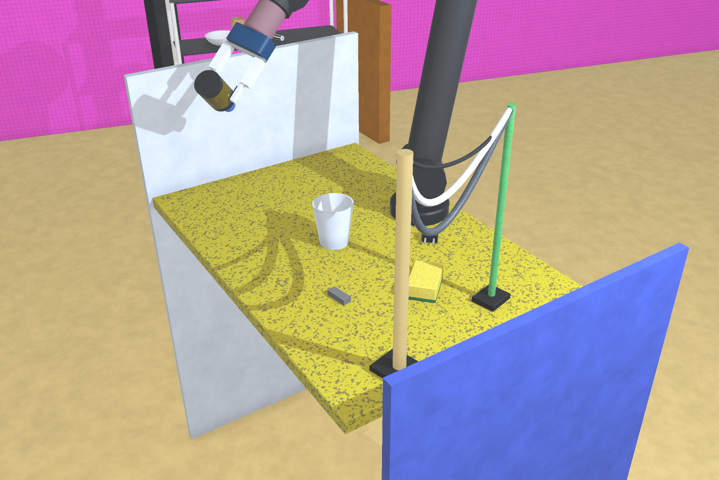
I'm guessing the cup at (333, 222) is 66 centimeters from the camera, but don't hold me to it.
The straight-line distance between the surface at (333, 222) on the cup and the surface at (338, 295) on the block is 19 centimeters.
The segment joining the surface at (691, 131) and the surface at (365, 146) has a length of 193 centimeters.
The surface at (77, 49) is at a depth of 416 centimeters.
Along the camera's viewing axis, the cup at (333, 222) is 159 centimeters out.
